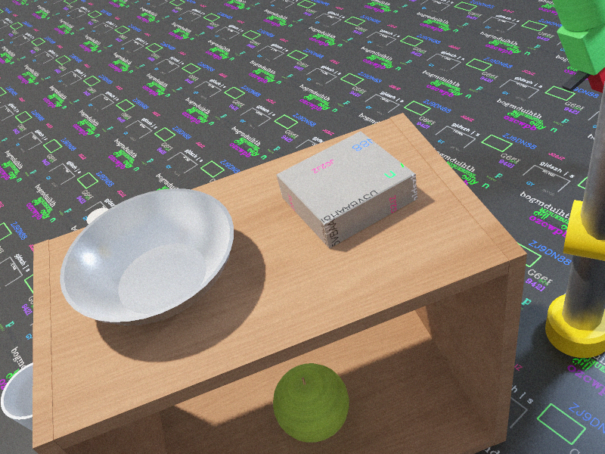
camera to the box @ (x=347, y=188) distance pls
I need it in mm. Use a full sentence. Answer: The depth at the box @ (x=347, y=188) is 460 millimetres.
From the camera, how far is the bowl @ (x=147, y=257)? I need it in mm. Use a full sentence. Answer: Along the camera's viewing axis, the bowl @ (x=147, y=257) is 480 millimetres out.
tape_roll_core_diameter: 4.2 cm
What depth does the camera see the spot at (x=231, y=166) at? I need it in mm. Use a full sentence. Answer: Relative to the camera, the spot at (x=231, y=166) sits at a depth of 1022 millimetres.
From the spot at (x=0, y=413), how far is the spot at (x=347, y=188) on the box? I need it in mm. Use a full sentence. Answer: From the spot at (x=347, y=188) on the box to the spot at (x=0, y=413) it is 567 millimetres.
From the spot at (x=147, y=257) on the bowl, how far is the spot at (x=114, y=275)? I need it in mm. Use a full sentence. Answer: The Euclidean distance from the spot at (x=147, y=257) on the bowl to the spot at (x=114, y=275) measures 29 millimetres.
